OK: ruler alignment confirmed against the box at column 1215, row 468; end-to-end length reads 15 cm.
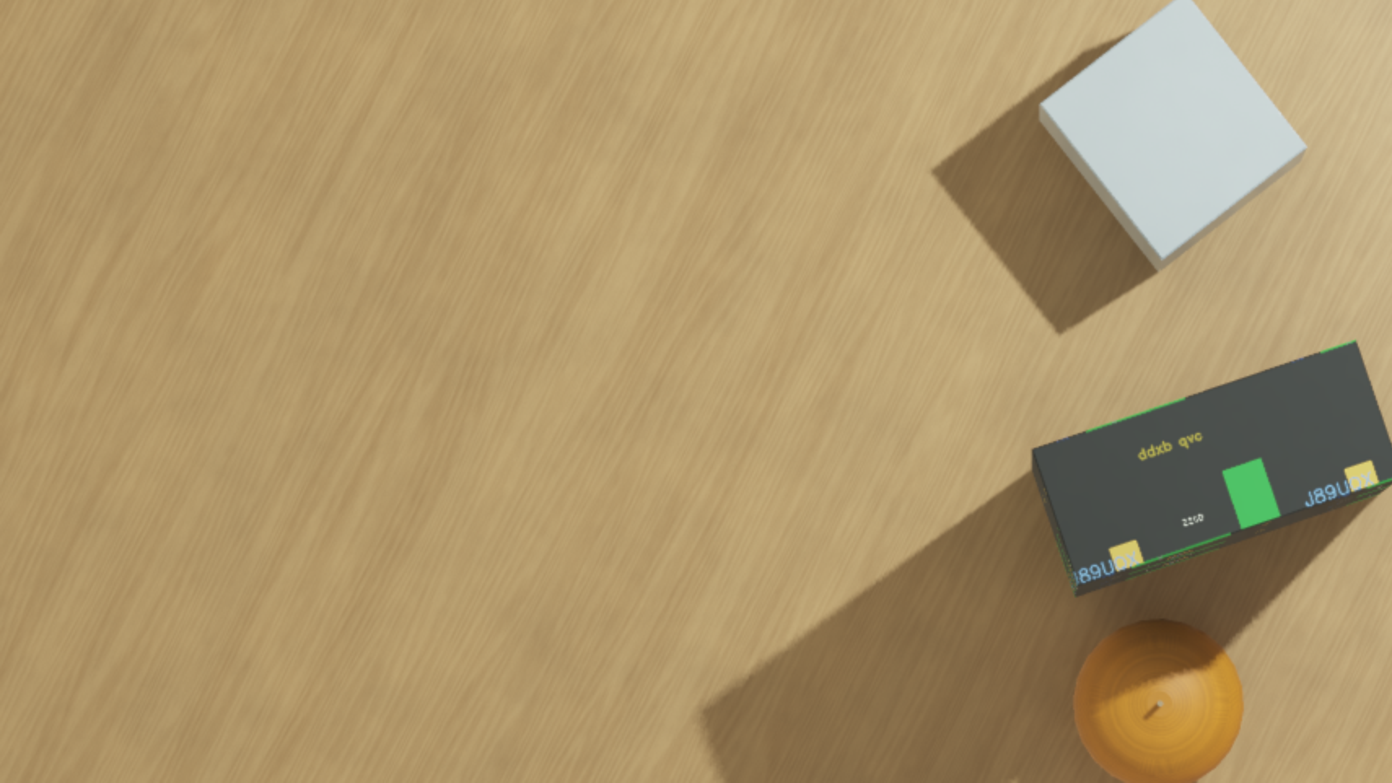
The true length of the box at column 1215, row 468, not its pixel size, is 15 cm.
